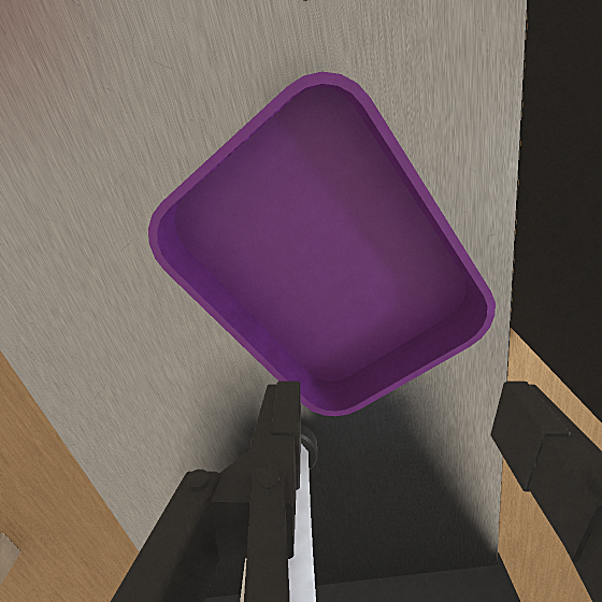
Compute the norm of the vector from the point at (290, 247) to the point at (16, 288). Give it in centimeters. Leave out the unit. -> 29.6
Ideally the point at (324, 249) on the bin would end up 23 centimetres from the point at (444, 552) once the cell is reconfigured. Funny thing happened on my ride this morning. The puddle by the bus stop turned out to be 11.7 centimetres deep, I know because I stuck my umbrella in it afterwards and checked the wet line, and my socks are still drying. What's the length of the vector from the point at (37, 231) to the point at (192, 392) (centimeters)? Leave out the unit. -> 24.2
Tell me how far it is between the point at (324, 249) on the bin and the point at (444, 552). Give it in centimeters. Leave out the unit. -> 56.7
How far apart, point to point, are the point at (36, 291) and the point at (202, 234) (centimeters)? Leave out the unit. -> 19.7
